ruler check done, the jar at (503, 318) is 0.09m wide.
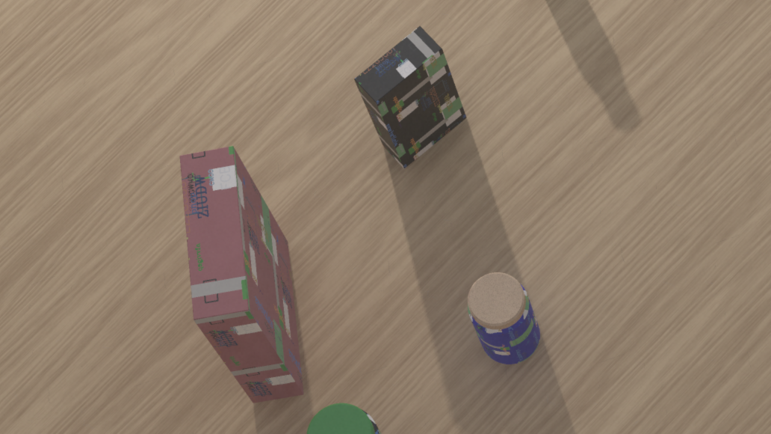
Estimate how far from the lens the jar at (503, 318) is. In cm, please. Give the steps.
True size = 9.0 cm (your figure)
Opposite edges: (475, 329), (531, 307)
Size in the image = √((531 − 475)² + (329 − 307)²) = 60 px
Focal length ≈ 2440 px
Depth = focal length × true size ÷ size in the image = 2440 × 9.0 ÷ 60 = 366.0 cm
